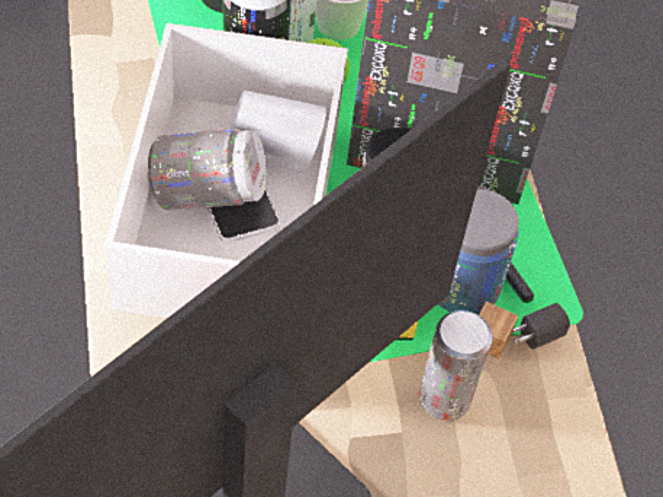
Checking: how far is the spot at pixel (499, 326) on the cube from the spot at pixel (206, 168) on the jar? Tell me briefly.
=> ~34.2 centimetres
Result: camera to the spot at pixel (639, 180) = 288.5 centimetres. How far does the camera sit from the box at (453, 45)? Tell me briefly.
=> 148.2 centimetres.
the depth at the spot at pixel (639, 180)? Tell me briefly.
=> According to the information above, 288.5 centimetres.
